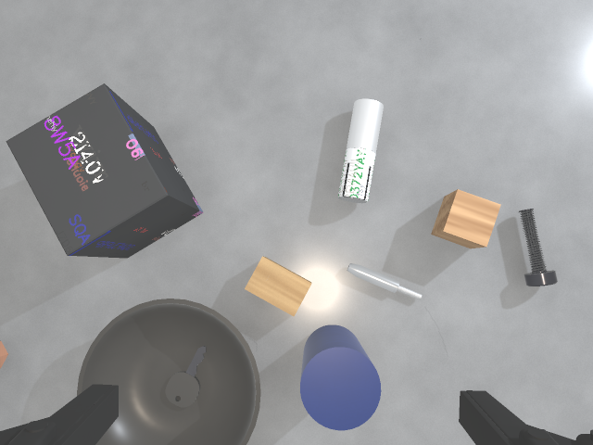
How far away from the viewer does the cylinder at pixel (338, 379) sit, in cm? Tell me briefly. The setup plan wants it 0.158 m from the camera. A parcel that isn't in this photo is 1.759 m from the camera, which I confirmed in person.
The z-distance from the camera to the cylinder at pixel (338, 379) is 21.9 cm.
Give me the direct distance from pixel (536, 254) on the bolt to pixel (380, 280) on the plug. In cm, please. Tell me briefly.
Between pixel (536, 254) on the bolt and pixel (380, 280) on the plug, the distance is 10.5 cm.
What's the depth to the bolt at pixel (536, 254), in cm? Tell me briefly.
In camera coordinates, the bolt at pixel (536, 254) has a depth of 29.1 cm.
